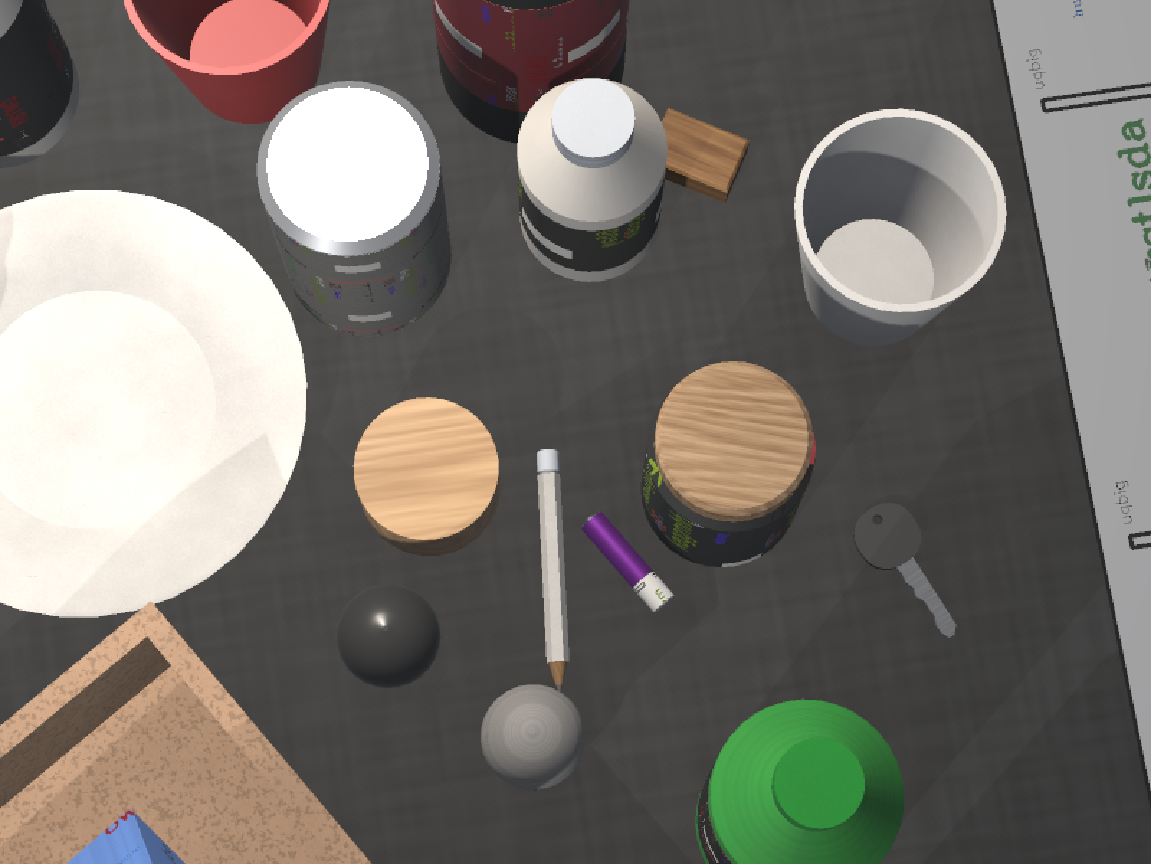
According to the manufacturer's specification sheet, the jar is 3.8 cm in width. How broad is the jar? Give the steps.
Actual span: about 3.8 cm (from the question)
Answer: 3.8 cm
